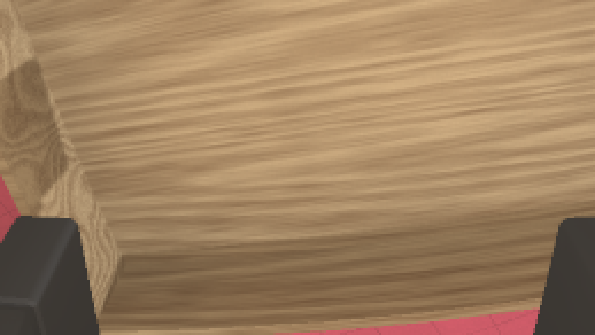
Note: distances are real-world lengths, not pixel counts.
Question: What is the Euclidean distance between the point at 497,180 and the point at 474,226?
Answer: Just about 1.5 cm.

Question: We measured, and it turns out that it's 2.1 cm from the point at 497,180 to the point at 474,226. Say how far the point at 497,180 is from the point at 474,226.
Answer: It's 2.1 cm.

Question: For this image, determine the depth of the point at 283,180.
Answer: Depth: 24.6 cm.

